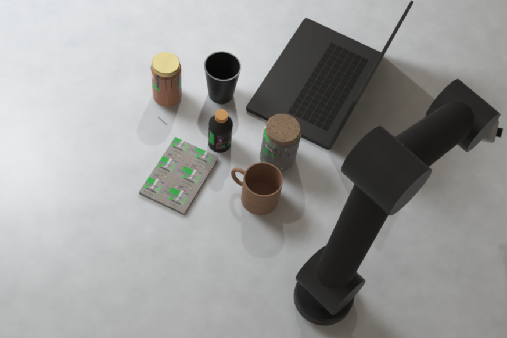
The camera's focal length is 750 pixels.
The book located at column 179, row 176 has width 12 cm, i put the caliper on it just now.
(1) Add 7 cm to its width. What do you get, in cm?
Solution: 19 cm
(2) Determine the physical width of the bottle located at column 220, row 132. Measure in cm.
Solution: 5 cm
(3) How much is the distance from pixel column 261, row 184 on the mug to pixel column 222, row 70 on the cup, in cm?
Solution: 32 cm
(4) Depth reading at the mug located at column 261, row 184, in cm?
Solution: 181 cm
